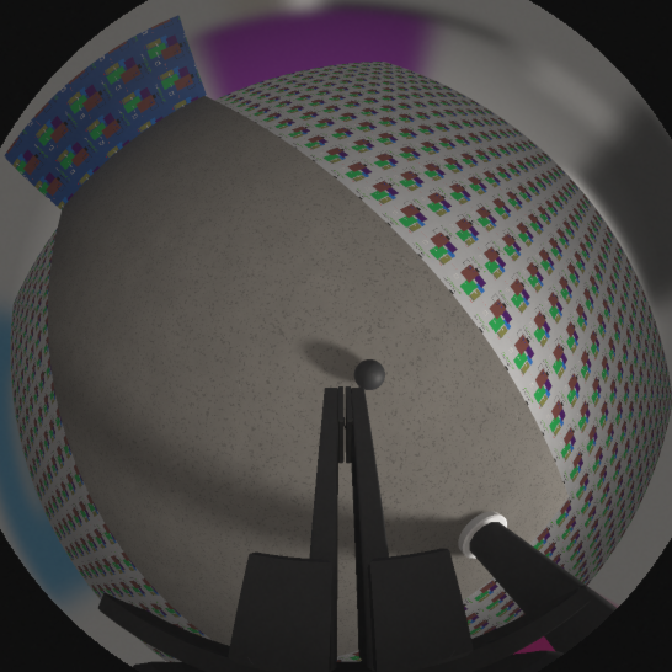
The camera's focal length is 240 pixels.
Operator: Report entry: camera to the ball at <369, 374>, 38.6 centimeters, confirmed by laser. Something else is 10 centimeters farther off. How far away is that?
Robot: 48.6 centimeters.
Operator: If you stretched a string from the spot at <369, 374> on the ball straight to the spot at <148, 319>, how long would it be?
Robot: 53.3 centimeters.
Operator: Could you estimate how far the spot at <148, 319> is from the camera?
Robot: 46.8 centimeters.
